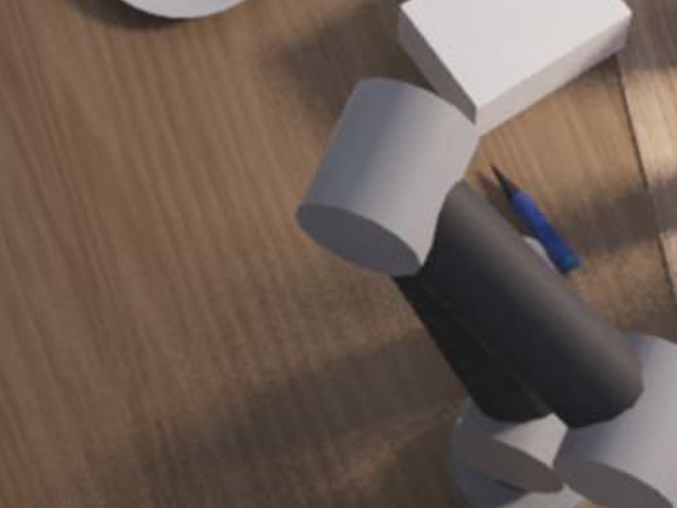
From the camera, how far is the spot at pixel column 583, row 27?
That's 2.35 meters.
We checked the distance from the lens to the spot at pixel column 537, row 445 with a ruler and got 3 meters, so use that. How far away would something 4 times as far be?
Going by the figure you gave, it's 12 meters.
